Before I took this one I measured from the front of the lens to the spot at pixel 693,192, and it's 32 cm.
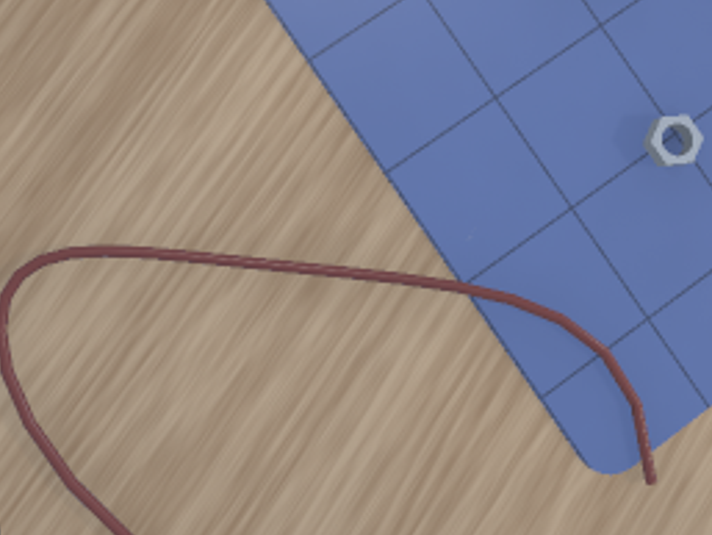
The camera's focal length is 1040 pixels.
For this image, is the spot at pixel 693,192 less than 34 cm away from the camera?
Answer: yes
